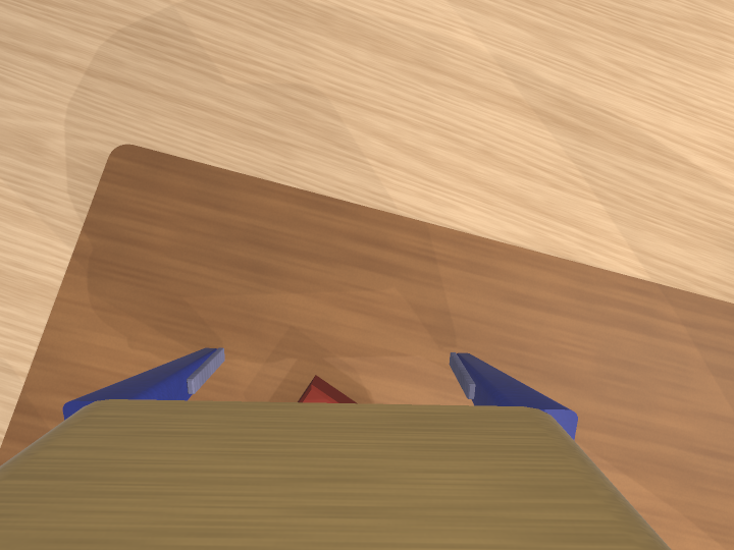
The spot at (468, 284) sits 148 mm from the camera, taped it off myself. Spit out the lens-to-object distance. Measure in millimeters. 148 mm.
